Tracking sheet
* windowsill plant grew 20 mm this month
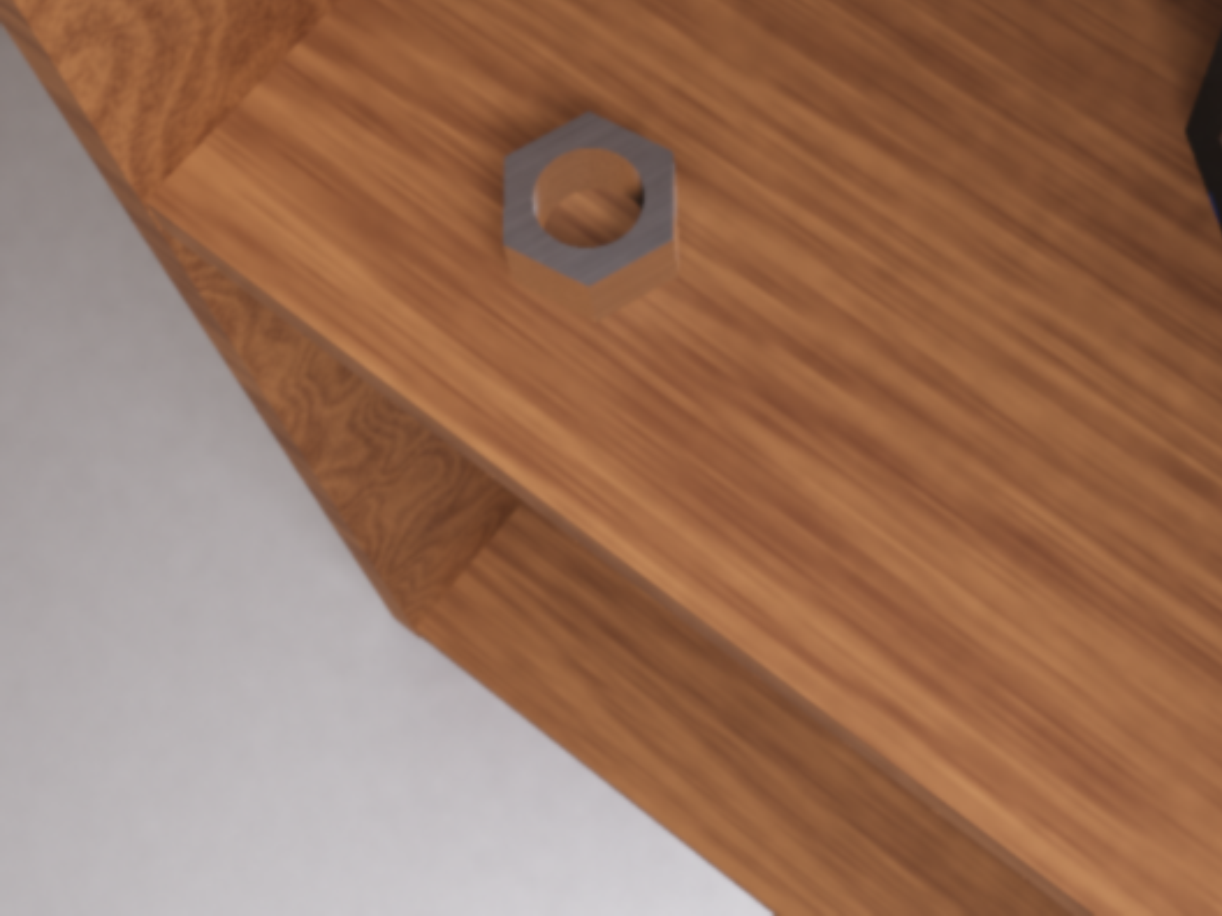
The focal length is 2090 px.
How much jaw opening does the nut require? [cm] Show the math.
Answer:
Depth ≈ 31.4 cm
Edges: (503, 219), (675, 214)
Apparent size = √((675 − 503)² + (219 − 214)²) = 172 px
True size = depth × apparent size ÷ focal length = 31.4 × 172 ÷ 2090 = 2.6 cm
